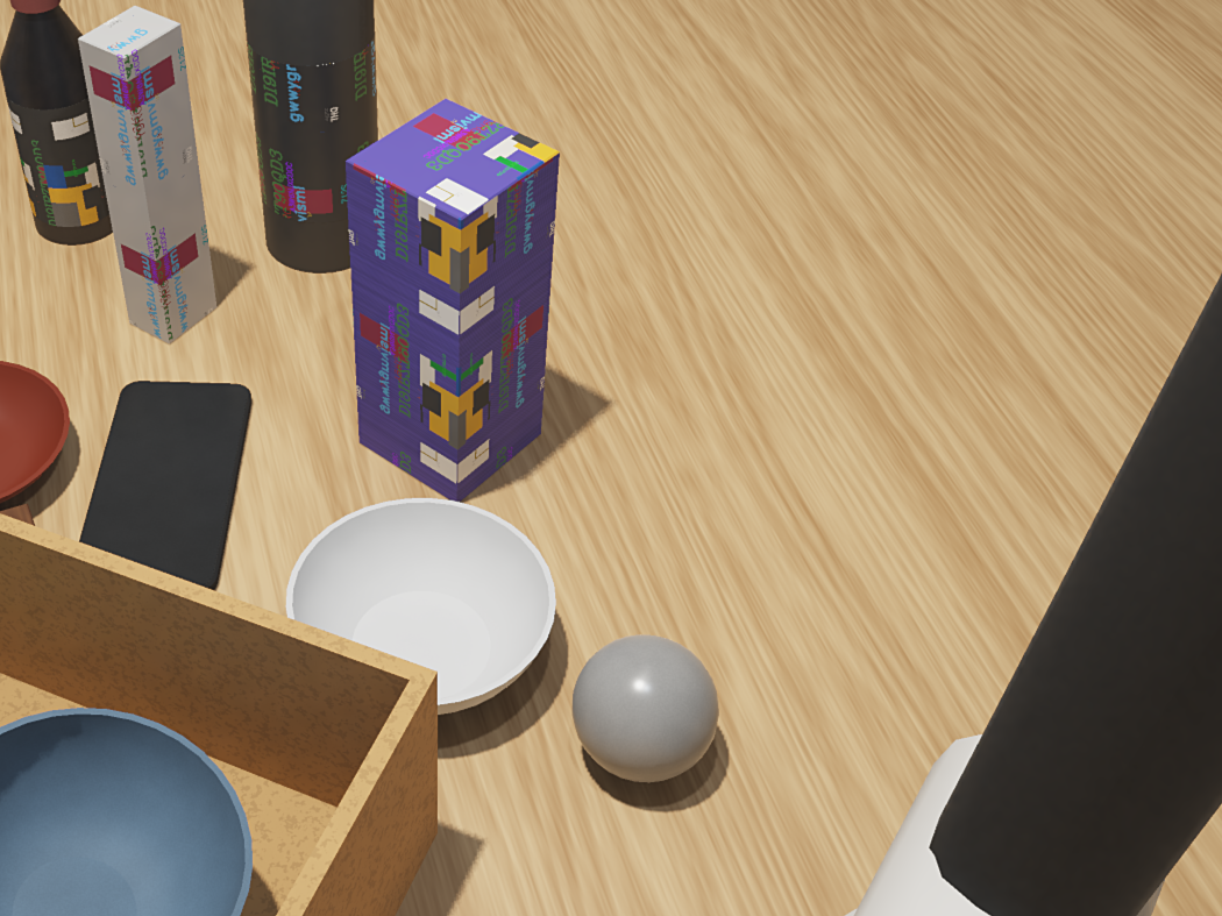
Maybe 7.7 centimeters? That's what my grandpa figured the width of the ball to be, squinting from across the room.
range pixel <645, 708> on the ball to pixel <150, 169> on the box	41 centimeters
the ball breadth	6.5 centimeters
